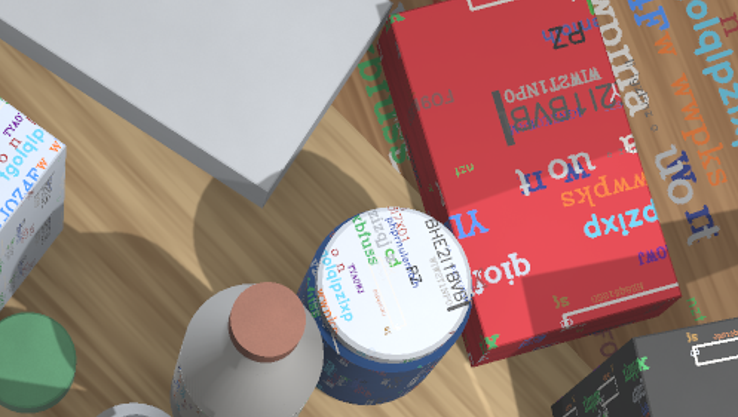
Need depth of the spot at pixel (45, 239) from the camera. about 1.48 meters
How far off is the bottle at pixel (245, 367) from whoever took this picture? about 1.32 meters
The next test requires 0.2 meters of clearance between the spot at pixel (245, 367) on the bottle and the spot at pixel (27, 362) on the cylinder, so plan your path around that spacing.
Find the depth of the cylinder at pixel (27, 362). about 1.48 meters
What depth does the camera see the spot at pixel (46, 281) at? about 1.51 meters
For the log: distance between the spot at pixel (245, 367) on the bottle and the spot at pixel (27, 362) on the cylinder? about 0.19 meters
